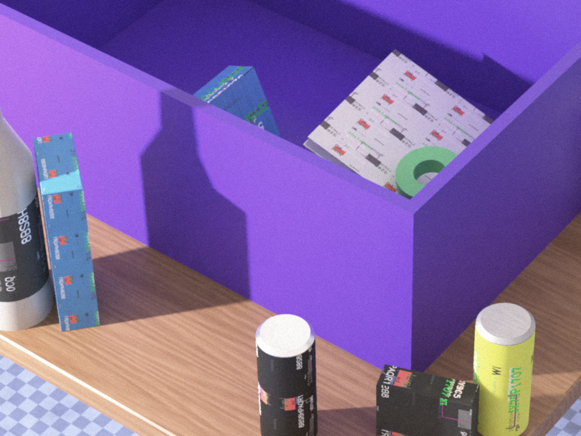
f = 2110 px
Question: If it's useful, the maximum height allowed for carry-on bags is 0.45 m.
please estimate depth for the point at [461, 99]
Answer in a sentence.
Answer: I'd estimate 2.2 m.

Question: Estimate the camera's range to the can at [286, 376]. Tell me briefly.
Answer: Approximately 1.87 m.

